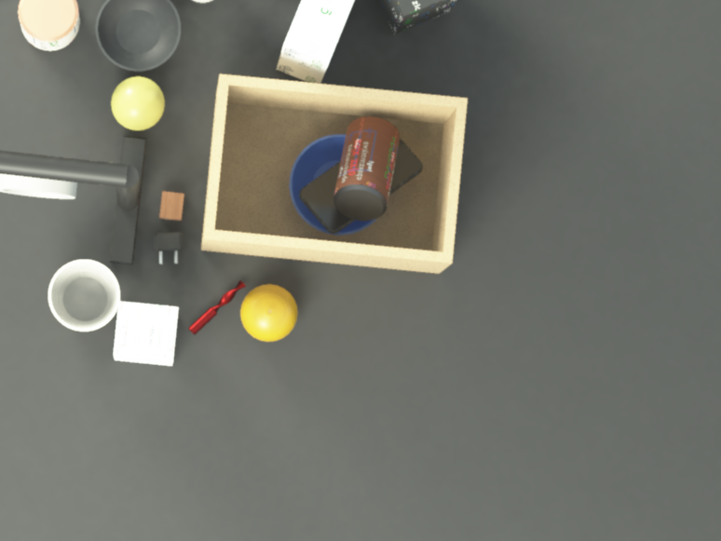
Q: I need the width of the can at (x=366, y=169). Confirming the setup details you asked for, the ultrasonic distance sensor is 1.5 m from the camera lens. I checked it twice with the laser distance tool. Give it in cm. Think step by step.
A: Distance from the camera ≈ 507.1 cm
Endpoints: (340, 163), (392, 173)
Size in pixels = √((392 − 340)² + (173 − 163)²) = 53 px
Focal length ≈ 4160 px
Physical size = distance from the camera × size in pixels / focal length = 507.1 × 53 / 4160 = 6.5 cm
